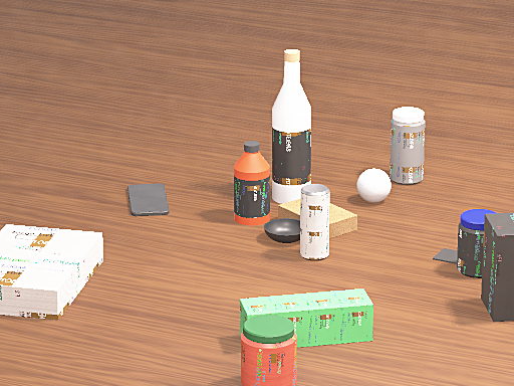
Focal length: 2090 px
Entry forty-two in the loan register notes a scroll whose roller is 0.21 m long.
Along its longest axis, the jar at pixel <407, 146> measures 0.15 m.
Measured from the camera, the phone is 4.11 m away.
